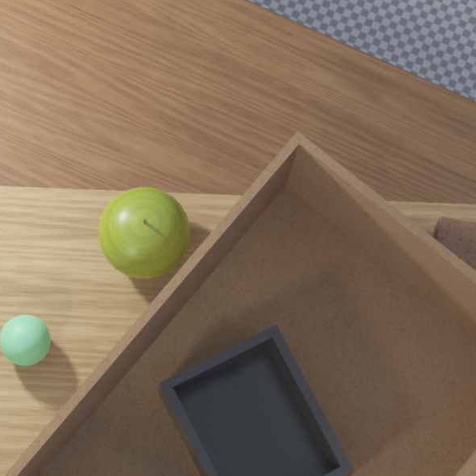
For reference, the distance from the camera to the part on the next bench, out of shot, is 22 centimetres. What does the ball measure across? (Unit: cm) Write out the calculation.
Distance from the camera ~ 148.6 cm
Endpoints: (0, 340), (50, 340)
Size in pixels = 50 - 0 = 50 px
Focal length ~ 1920 px
Physical size = distance from the camera * size in pixels / focal length = 148.6 * 50 / 1920 = 3.9 cm
